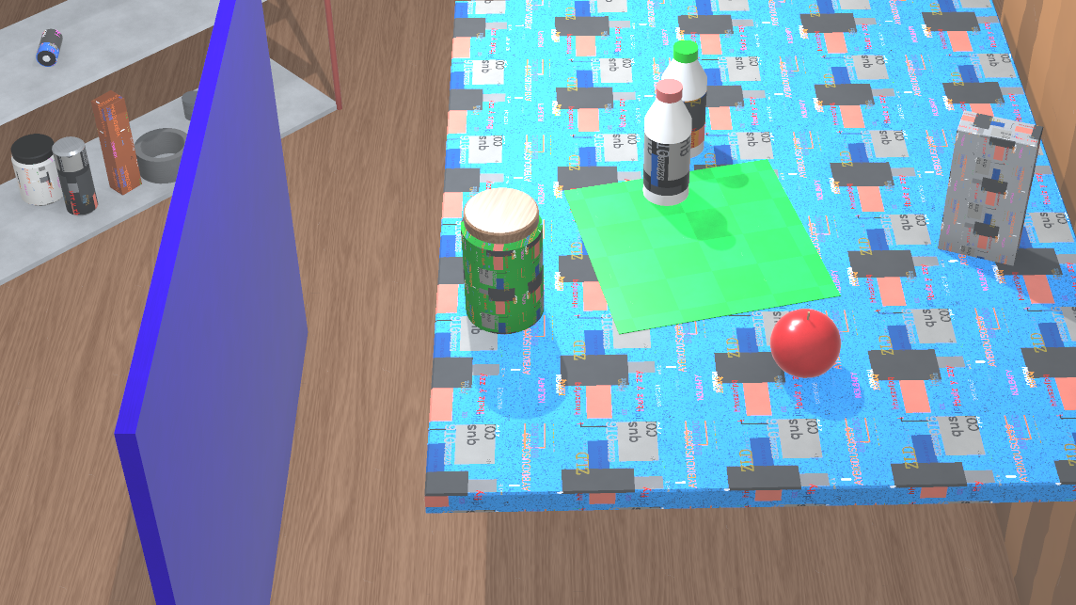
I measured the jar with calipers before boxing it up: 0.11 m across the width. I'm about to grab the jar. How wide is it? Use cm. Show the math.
Real size = 11.0 cm (as stated)
So the width is 11.0 cm.
